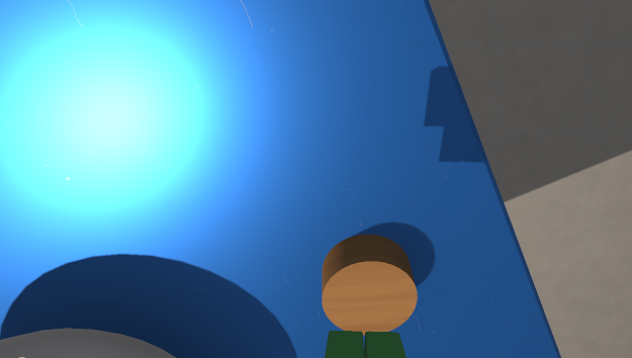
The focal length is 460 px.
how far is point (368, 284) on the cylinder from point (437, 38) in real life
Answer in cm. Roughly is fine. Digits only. 11
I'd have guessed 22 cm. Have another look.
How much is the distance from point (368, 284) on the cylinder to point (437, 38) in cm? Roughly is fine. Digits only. 11
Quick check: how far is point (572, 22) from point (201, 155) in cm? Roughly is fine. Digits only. 110
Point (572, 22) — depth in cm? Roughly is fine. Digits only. 104
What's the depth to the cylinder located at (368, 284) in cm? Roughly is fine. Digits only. 20
